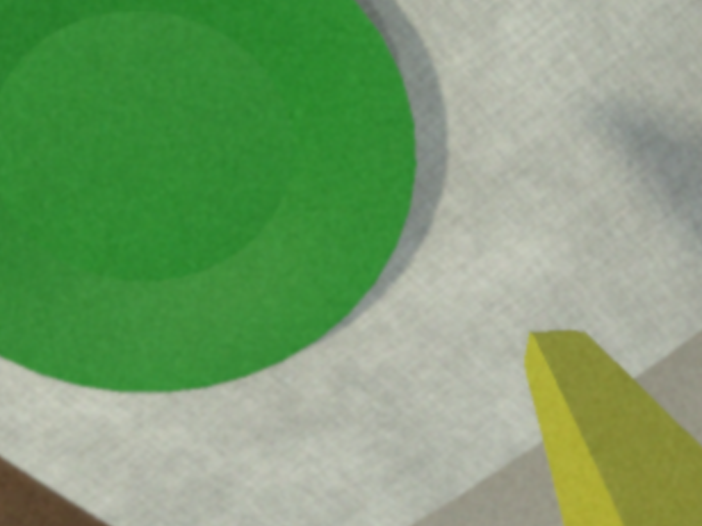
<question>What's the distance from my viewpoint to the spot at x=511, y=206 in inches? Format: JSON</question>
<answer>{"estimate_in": 16.5}</answer>
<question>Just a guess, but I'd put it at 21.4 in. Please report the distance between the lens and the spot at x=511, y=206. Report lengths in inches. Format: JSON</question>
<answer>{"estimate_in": 16.5}</answer>
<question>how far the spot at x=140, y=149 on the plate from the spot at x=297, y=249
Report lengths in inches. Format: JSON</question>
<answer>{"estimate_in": 3}</answer>
